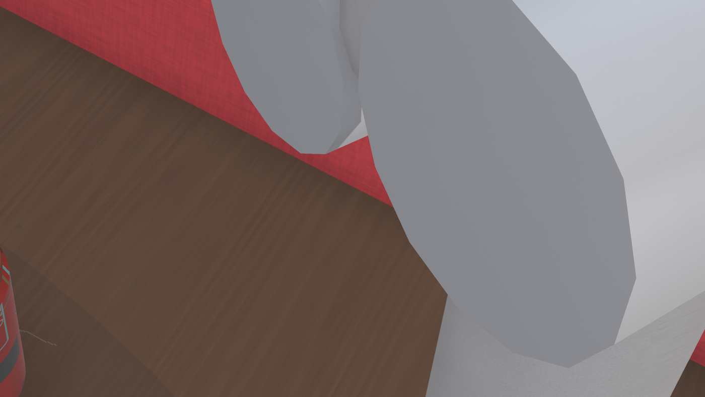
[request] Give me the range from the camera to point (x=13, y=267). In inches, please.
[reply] I'd say 31 inches.
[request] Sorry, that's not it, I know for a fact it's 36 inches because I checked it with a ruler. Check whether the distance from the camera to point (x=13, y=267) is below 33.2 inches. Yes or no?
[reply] No.
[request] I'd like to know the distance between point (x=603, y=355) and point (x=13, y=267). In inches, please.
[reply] It comes to 25.4 inches.
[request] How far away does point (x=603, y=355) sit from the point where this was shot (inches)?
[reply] Depth: 14.4 inches.
